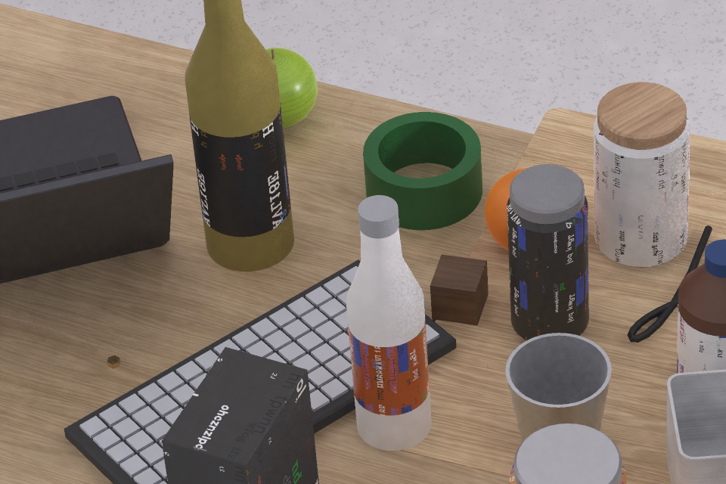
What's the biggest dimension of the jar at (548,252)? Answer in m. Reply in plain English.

Along its longest axis, the jar at (548,252) measures 0.14 m.

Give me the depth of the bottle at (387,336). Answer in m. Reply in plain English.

The bottle at (387,336) has a depth from the camera of 2.21 m.

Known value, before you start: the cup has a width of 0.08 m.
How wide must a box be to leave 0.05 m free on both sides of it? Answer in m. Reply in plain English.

It works out to 0.18 m.

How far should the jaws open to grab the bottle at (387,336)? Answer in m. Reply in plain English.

The span of the bottle at (387,336) from edge to edge is 0.06 m.

